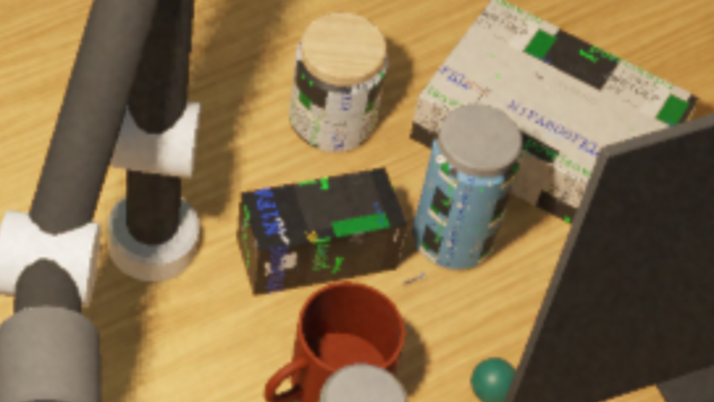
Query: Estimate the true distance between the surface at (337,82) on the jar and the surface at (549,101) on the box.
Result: Approx. 0.2 metres
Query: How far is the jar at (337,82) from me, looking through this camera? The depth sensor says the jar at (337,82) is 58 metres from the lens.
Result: It looks closer to 1.45 metres, so I'd double-check that 58 metres.
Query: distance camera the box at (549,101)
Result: Approx. 1.49 metres
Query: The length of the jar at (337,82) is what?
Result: Approx. 0.12 metres
